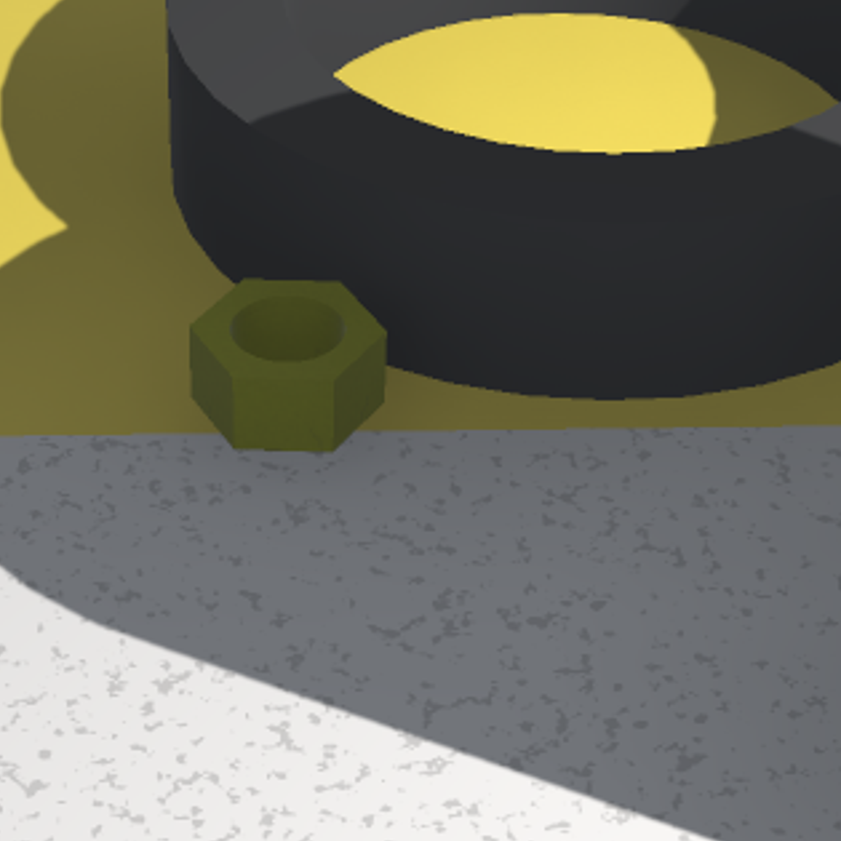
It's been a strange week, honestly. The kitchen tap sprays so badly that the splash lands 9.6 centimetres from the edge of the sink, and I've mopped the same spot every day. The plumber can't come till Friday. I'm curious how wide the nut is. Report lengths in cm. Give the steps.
Distance from the camera ≈ 31.8 cm
Edge pixels: (190, 365), (383, 365)
Size in the image = 383 - 190 = 193 px
Focal length ≈ 2830 px
Physical size = distance from the camera * size in the image / focal length = 31.8 * 193 / 2830 = 2.2 cm
